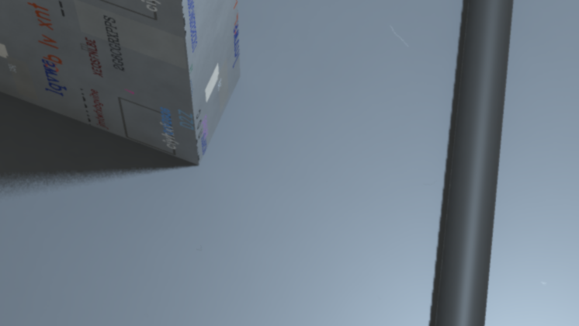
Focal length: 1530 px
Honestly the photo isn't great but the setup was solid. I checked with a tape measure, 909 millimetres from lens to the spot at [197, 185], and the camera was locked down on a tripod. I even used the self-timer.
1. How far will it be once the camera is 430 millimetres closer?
479 millimetres
